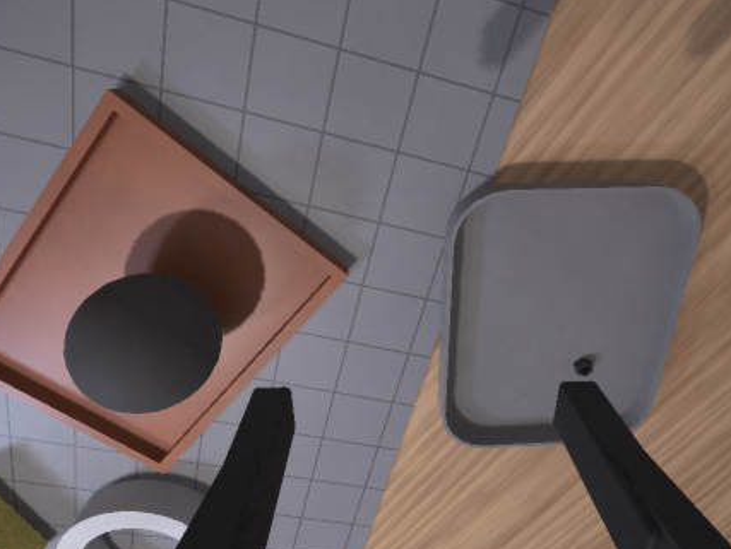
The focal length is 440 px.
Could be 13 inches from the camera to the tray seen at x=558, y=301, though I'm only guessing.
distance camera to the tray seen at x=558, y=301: 9.9 inches
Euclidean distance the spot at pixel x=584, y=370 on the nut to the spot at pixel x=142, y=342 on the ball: 9.6 inches
